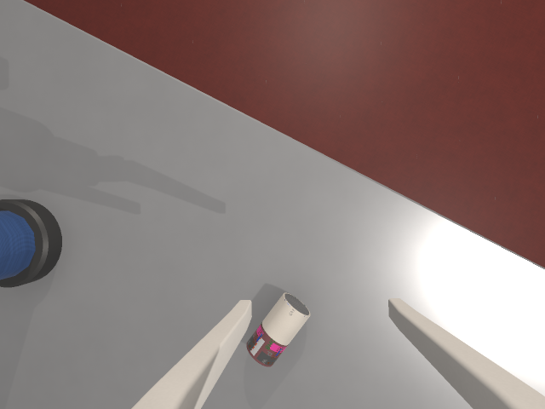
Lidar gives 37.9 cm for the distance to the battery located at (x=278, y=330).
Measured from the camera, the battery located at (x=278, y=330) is 37.9 cm away.
